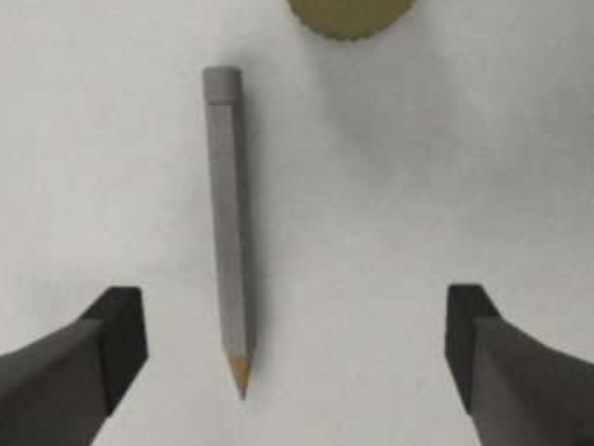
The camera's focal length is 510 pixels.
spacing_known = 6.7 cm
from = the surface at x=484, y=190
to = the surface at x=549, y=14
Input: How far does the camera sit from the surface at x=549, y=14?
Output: 17 cm.
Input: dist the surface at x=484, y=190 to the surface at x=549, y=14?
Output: 6.7 cm.
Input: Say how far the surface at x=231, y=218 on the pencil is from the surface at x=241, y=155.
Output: 2.3 cm.
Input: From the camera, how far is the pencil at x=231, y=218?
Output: 18.1 cm.
